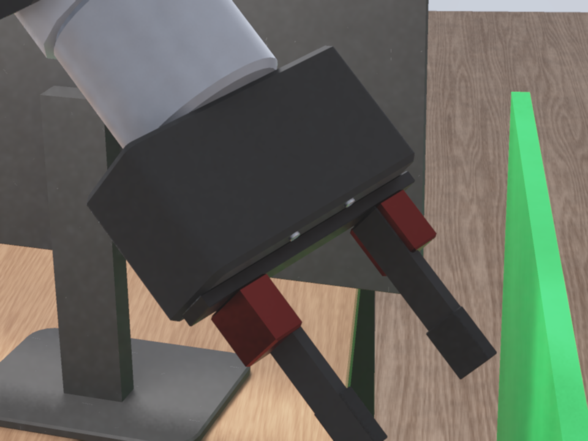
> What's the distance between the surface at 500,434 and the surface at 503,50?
310.9 cm
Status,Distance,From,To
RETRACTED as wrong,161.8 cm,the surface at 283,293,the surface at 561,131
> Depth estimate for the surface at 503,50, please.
476.1 cm
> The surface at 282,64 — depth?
119 cm
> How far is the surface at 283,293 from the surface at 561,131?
264 cm
